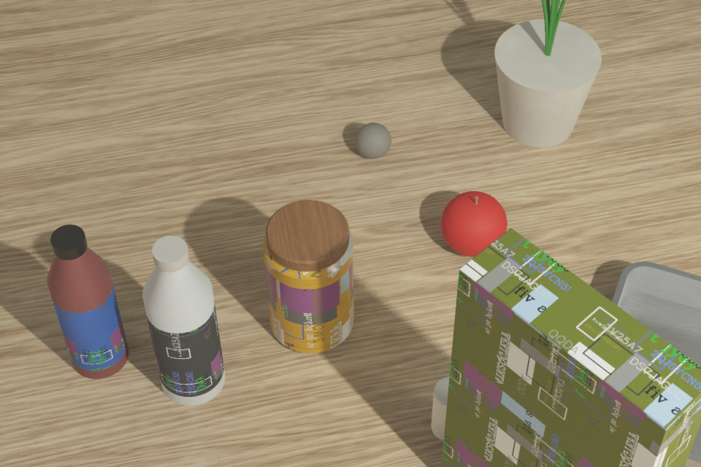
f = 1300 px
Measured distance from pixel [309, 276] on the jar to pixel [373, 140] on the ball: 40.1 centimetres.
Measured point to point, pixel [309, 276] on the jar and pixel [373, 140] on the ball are 40.1 centimetres apart.
